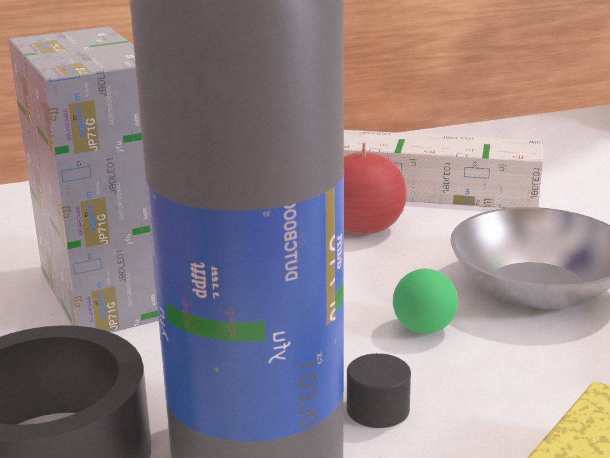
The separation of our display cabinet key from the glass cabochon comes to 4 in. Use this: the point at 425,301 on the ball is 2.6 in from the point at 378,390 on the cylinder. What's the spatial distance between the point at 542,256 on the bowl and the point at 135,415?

It comes to 9.5 in.

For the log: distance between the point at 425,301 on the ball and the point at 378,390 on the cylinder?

It comes to 2.6 in.

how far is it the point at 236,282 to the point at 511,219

It comes to 9.5 in.

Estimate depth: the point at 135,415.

The depth is 13.7 in.

